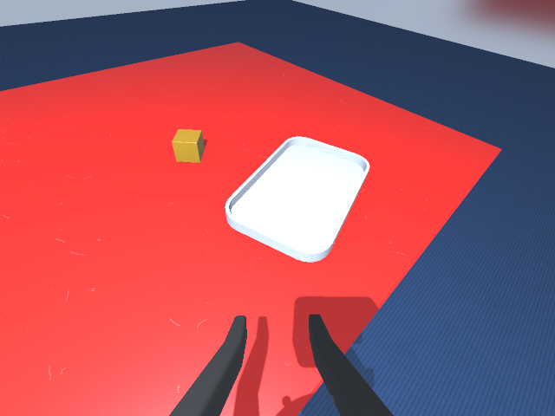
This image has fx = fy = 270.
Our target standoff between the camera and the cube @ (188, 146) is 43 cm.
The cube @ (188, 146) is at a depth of 37.5 cm.
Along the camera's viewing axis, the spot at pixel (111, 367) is 21.2 cm out.
